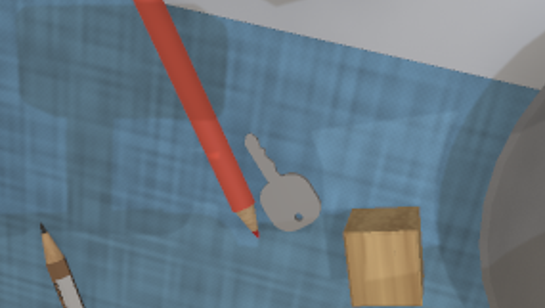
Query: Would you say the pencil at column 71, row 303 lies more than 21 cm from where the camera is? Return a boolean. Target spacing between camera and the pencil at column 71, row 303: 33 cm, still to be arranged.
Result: true
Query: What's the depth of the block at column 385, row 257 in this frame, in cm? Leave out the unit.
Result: 22
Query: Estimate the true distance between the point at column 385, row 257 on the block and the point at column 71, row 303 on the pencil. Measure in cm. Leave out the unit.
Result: 17
